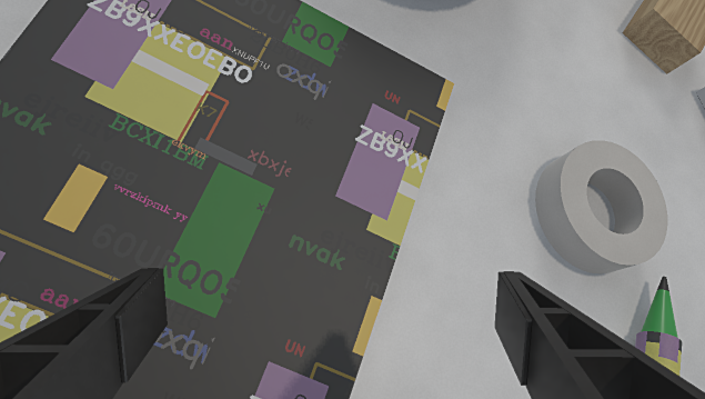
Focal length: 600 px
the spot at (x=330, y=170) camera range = 241 millimetres
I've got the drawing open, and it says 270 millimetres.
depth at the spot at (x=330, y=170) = 270 millimetres
